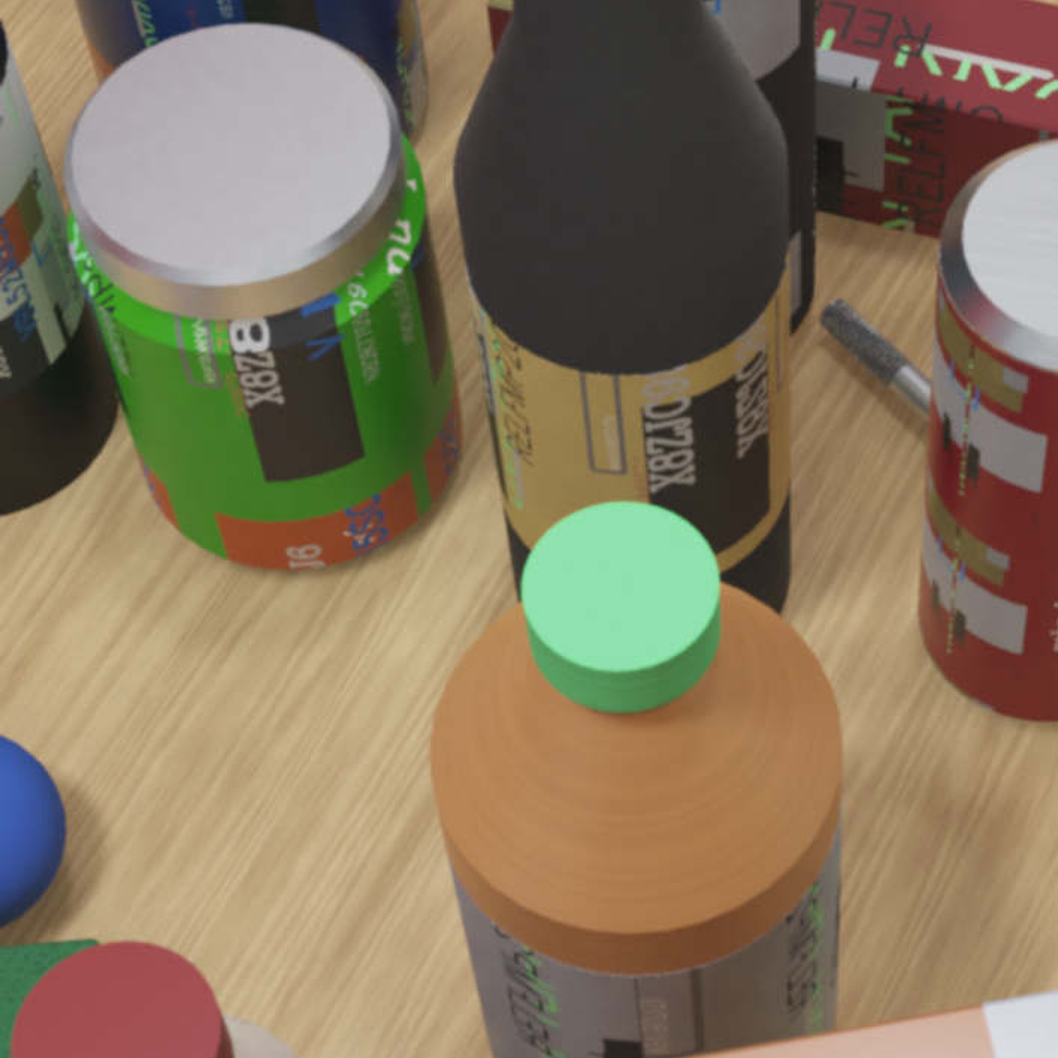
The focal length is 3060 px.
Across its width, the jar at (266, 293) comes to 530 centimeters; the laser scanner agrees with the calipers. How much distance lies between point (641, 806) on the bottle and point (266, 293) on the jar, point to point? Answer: 15.3 centimeters
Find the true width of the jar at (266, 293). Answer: That 530 centimeters doesn't fit this picture. I'd estimate 6.8 centimeters.
